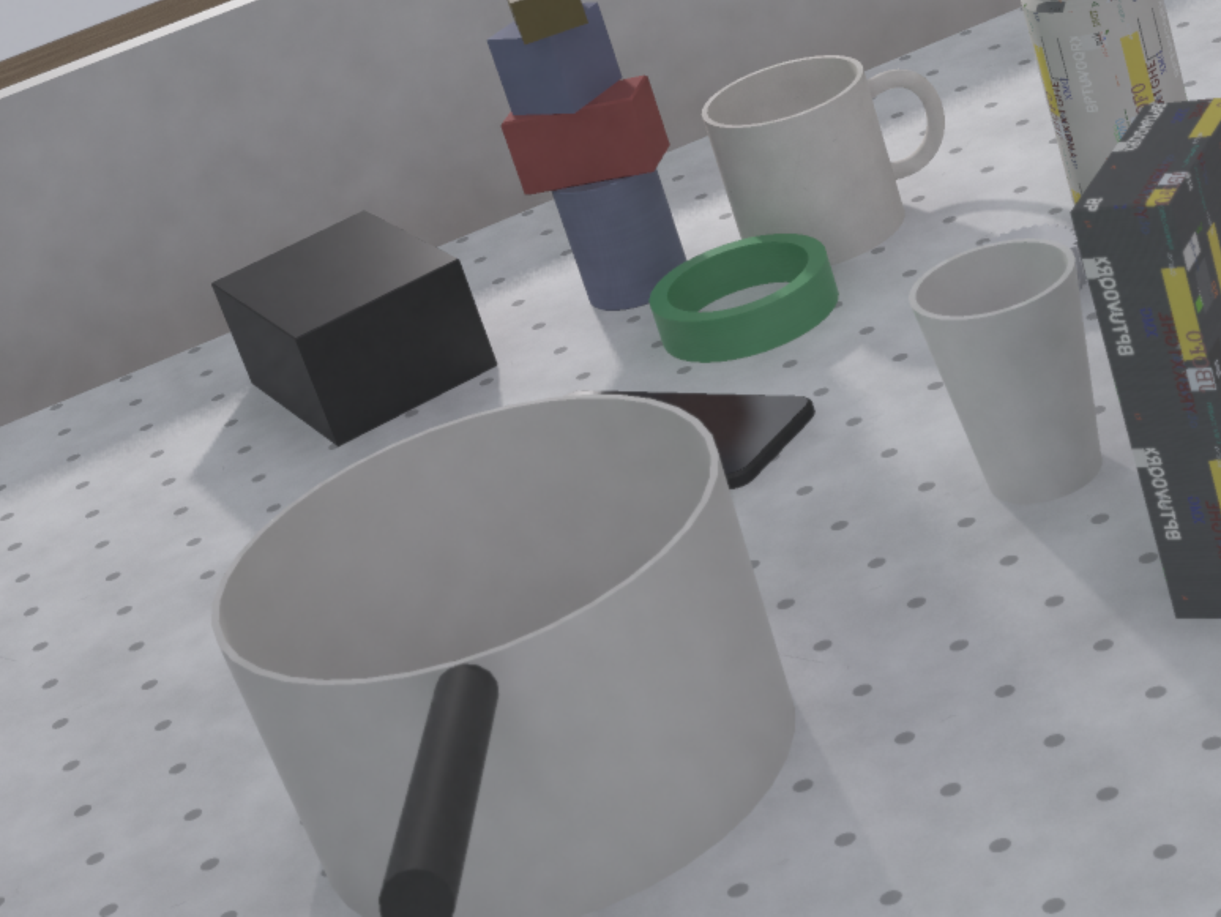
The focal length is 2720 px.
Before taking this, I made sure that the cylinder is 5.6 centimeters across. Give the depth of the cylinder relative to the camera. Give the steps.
True size = 5.6 cm (your figure)
Edges: (574, 255), (673, 223)
Apparent size = √((673 − 574)² + (255 − 223)²) = 104 px
Distance = focal length × true size ÷ apparent size = 2720 × 5.6 ÷ 104 = 146.5 cm
